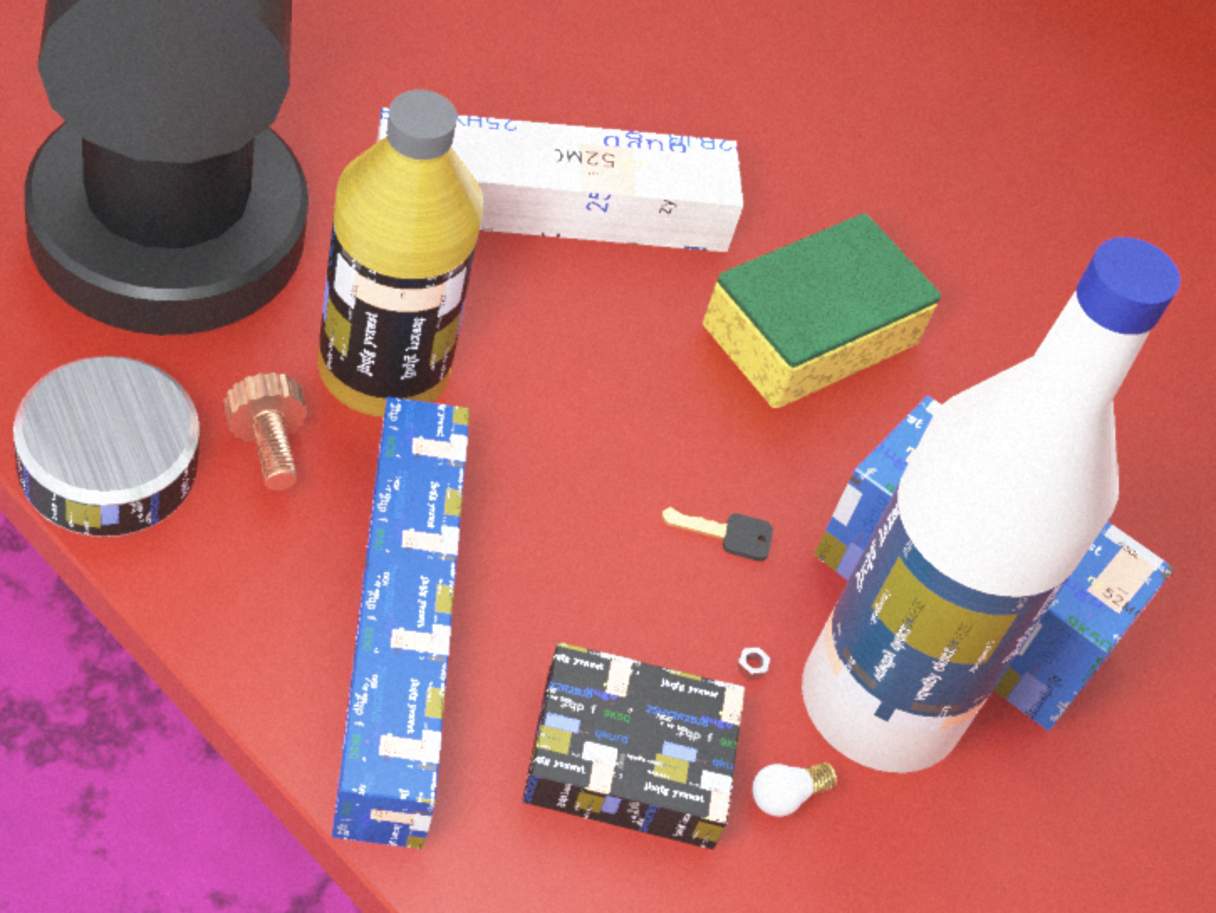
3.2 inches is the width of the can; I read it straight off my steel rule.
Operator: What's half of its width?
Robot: 1.6 inches
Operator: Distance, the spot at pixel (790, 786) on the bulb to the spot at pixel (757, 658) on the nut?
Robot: Approx. 3 inches
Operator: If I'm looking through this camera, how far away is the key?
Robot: Approx. 38 inches
